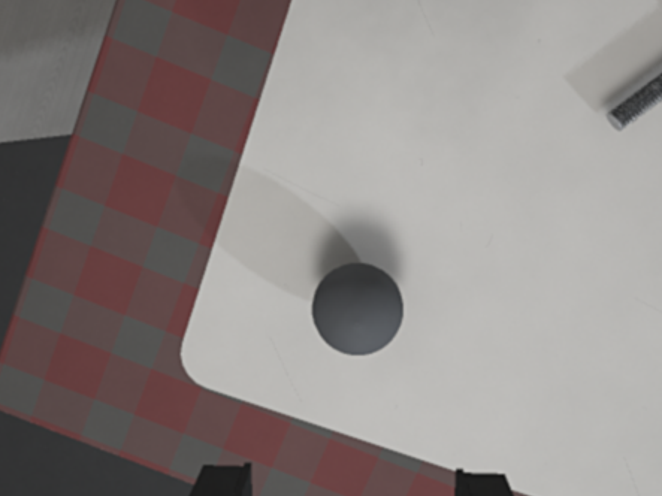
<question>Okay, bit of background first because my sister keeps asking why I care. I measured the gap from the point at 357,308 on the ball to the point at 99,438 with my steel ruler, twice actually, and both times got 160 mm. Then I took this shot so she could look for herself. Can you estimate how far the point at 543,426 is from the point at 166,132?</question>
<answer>About 231 mm.</answer>
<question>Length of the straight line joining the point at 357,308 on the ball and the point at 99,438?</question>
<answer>160 mm.</answer>
